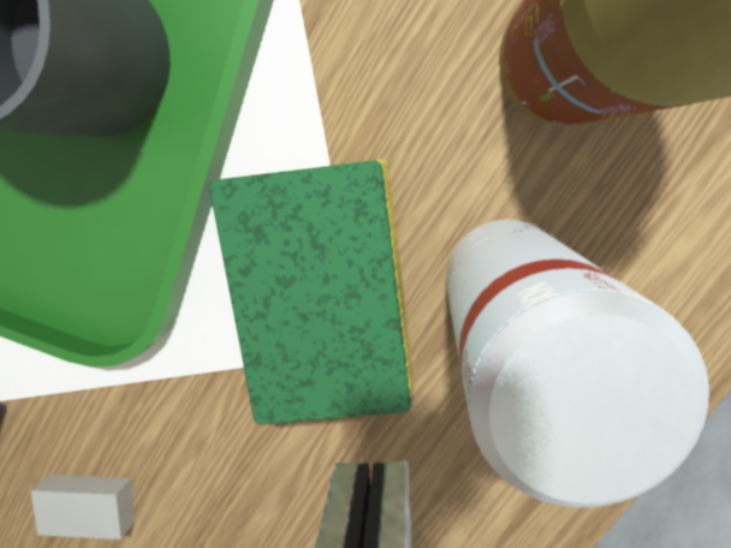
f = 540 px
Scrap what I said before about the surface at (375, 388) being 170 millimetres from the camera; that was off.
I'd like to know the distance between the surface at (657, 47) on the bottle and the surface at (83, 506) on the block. 311 millimetres
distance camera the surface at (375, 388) 217 millimetres
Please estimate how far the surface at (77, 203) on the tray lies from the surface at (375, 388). 160 millimetres
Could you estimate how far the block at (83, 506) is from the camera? 279 millimetres
